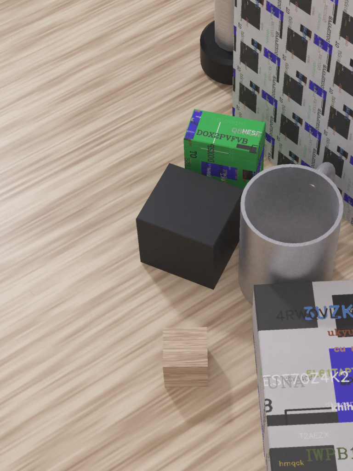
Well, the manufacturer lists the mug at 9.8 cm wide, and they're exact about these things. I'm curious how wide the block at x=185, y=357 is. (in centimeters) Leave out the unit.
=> 4.4
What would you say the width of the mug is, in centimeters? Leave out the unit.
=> 9.8
